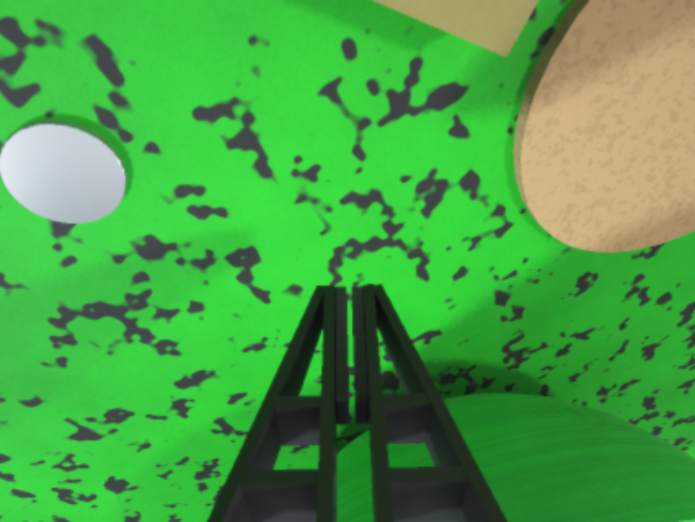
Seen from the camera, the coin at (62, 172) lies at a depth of 4.2 inches.
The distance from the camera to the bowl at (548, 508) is 4.8 inches.
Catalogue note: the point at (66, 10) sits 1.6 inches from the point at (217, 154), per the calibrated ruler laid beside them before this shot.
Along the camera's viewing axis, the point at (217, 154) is 4.9 inches out.
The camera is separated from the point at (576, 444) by 5.9 inches.
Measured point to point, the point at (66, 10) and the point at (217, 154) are 1.6 inches apart.
